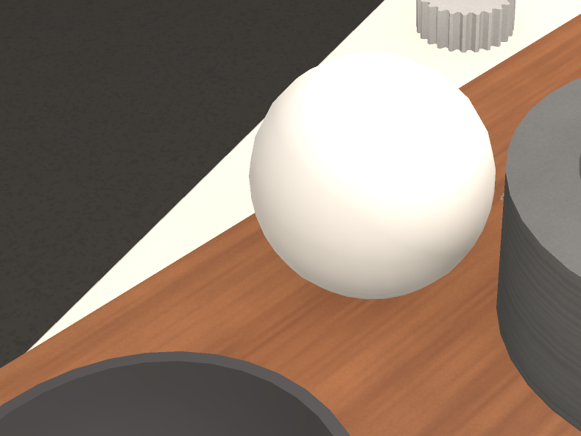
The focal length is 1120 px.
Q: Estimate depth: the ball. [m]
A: 0.272
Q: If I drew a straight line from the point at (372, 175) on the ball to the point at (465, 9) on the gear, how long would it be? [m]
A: 0.159
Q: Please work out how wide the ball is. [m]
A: 0.064
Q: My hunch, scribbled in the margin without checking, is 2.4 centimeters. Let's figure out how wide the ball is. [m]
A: 0.064
